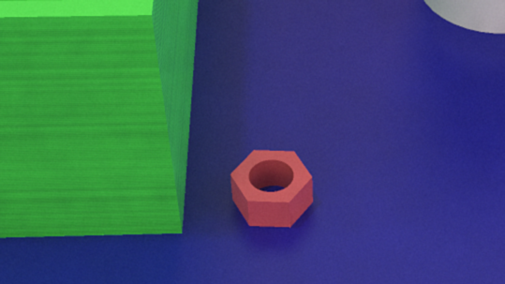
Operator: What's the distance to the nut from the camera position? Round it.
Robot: About 0.37 meters.
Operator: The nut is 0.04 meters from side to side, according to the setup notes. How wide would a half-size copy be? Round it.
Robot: That comes to 0.02 meters.
